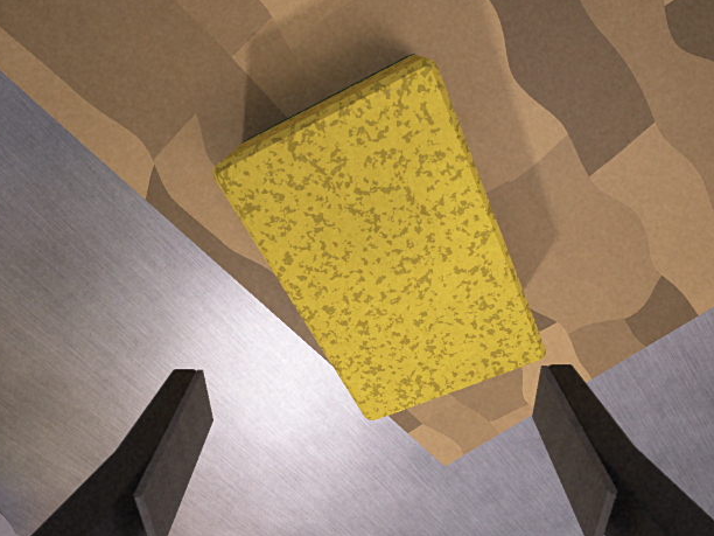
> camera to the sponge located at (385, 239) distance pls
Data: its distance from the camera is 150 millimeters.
That's 150 millimeters.
